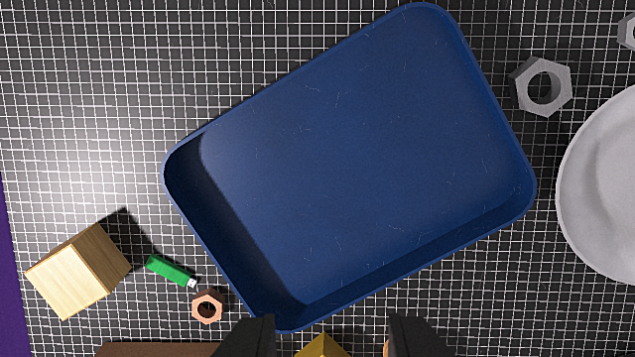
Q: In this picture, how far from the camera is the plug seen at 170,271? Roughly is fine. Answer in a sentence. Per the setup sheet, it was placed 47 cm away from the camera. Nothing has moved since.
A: I'll go with the given 47 cm.
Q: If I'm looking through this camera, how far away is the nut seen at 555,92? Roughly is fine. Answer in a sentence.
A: It's 41 cm away.
